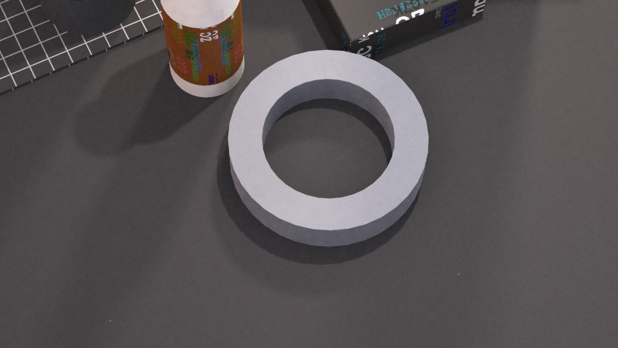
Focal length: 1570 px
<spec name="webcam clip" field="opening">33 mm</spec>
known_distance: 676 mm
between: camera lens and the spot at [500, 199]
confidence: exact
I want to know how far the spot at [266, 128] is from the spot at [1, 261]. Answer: 126 mm.
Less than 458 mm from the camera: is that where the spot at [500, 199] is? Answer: No.
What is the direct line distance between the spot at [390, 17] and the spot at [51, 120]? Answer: 155 mm.
